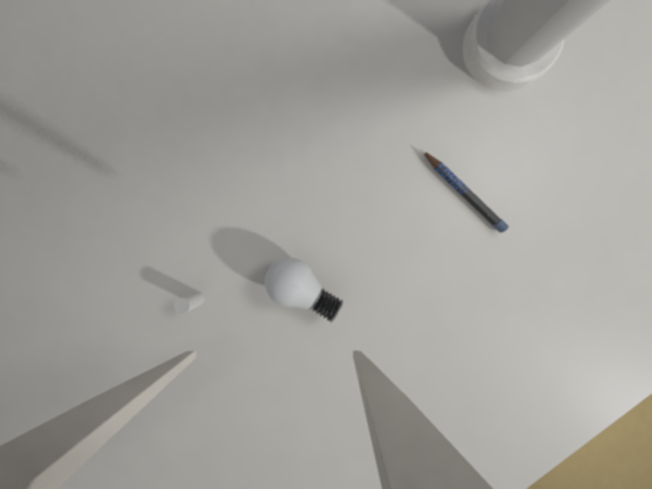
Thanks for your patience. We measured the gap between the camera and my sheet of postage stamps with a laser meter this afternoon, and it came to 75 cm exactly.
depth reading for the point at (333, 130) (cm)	28.1
